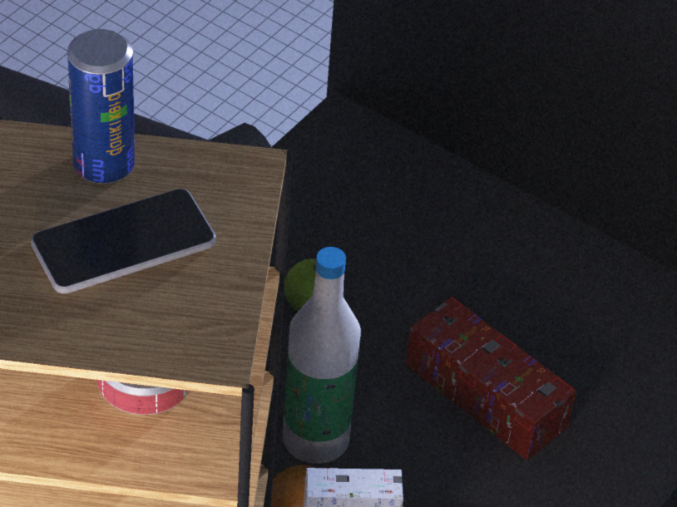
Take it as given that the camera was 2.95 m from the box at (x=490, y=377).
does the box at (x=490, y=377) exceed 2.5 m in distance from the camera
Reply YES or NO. YES
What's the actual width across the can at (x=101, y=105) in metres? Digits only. 0.06
